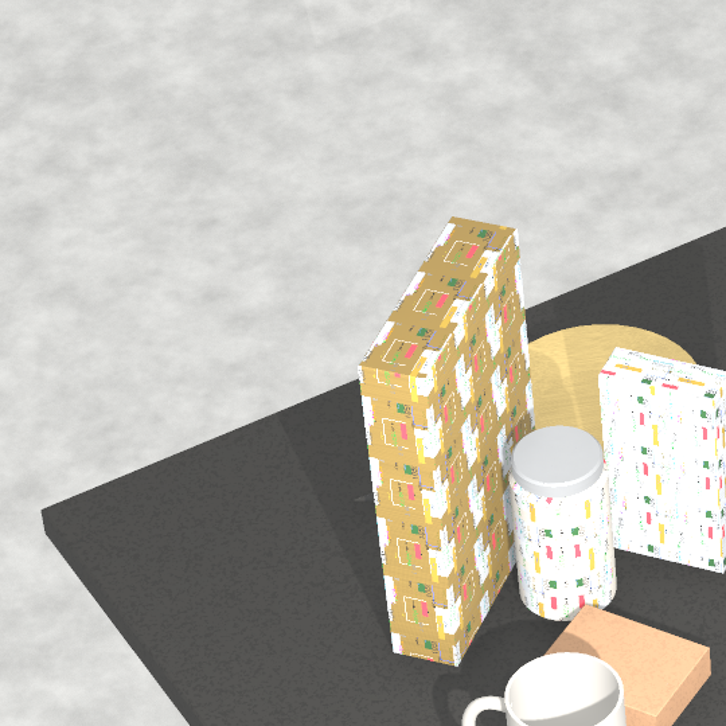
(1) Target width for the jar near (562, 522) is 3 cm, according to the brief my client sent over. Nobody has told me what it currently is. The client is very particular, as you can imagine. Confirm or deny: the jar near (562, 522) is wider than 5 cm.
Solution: Yes.
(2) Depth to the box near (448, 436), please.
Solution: It's 328 cm away.
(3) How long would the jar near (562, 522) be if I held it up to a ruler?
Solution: It comes to about 16 cm.
